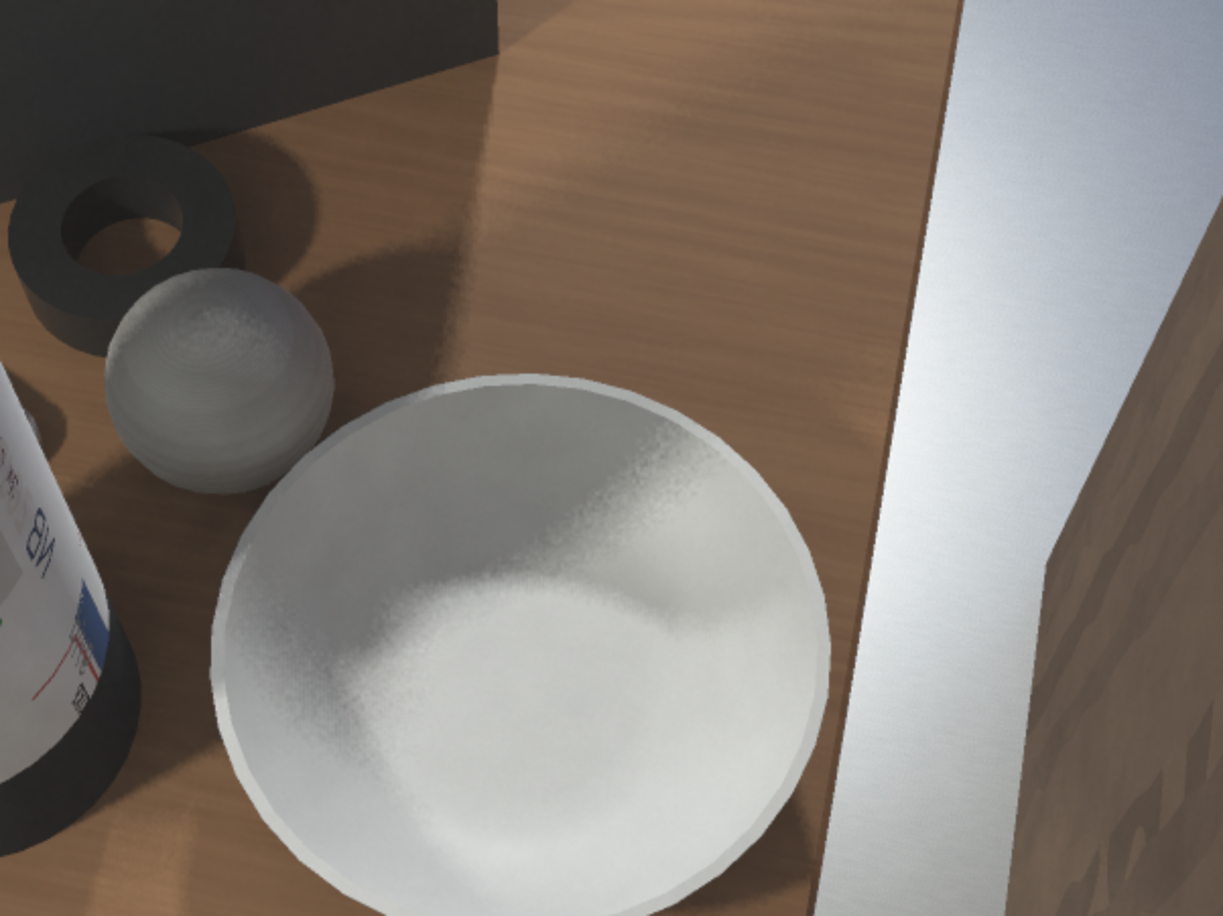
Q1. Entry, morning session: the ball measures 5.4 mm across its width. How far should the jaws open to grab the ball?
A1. I think there's been a mix-up: it looks like 5.4 centimetres, not 5.4 mm.

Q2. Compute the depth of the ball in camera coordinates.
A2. 46.6 centimetres or so.

